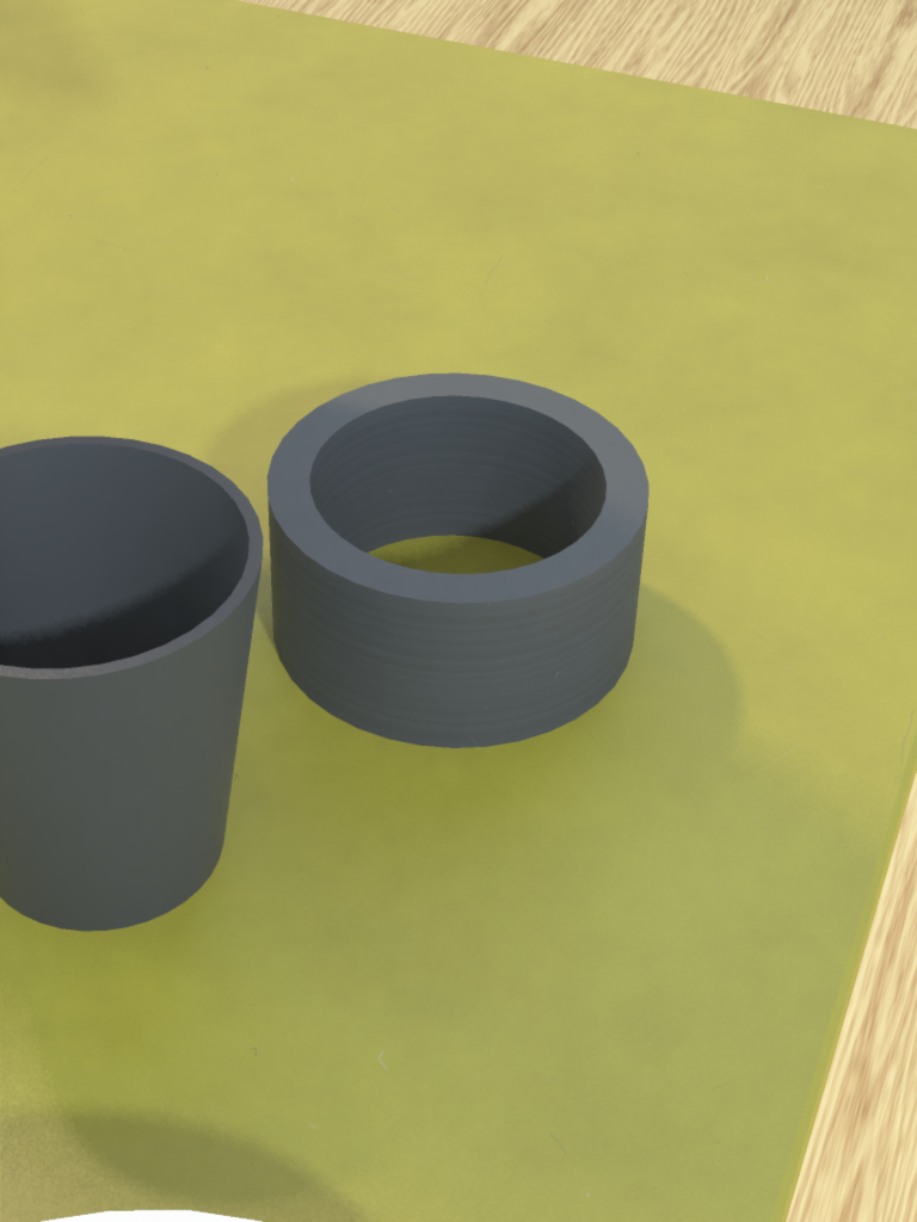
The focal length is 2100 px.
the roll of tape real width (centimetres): 9.4
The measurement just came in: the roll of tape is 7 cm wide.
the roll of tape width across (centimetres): 7
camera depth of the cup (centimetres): 32.1
